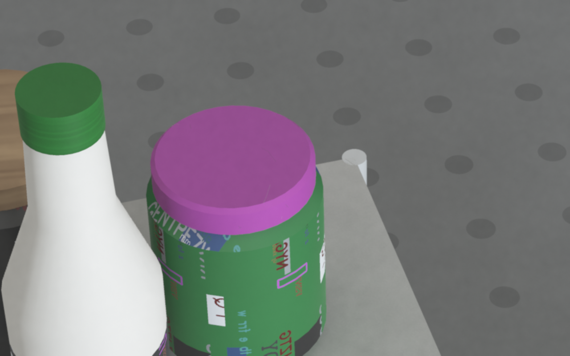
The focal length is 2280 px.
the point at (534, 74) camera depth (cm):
149.3
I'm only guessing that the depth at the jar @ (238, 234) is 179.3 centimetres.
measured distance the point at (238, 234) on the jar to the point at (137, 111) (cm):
54.7
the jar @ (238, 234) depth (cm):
93.9
